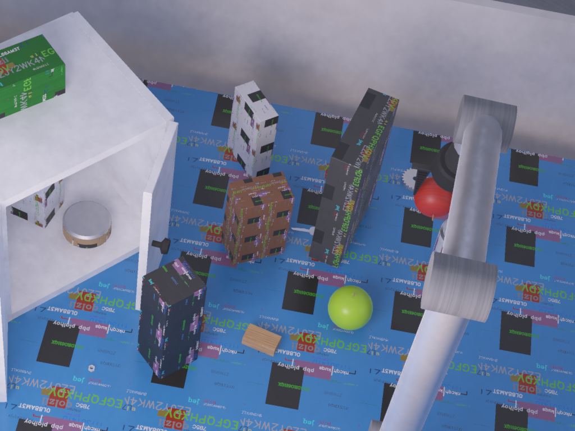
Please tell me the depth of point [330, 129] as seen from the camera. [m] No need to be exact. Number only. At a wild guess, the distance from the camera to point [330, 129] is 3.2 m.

2.8

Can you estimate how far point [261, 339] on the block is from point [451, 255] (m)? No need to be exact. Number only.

0.7

